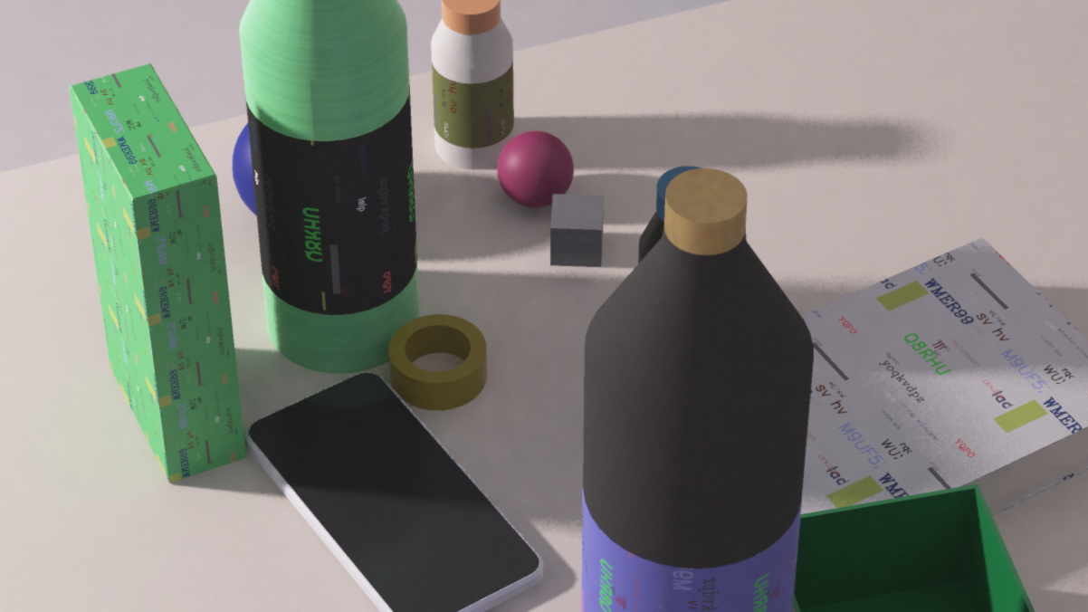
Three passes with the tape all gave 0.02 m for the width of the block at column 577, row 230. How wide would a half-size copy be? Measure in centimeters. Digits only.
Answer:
1
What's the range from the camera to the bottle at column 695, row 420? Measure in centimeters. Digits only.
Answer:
83.9
